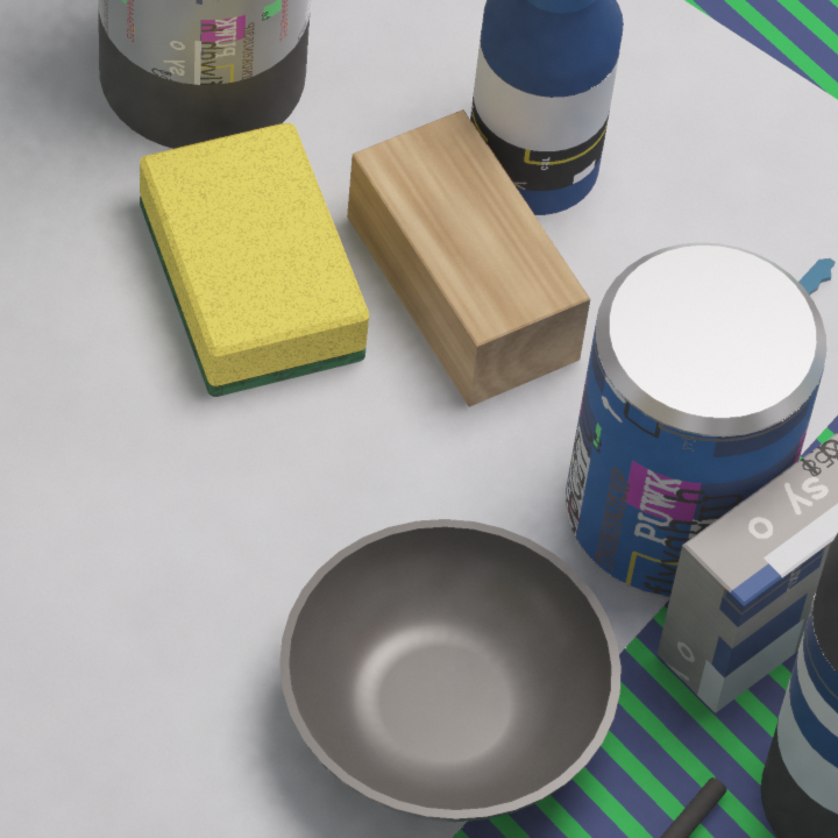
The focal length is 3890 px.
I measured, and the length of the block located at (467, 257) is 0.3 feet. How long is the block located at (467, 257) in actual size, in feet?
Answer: 0.3 feet
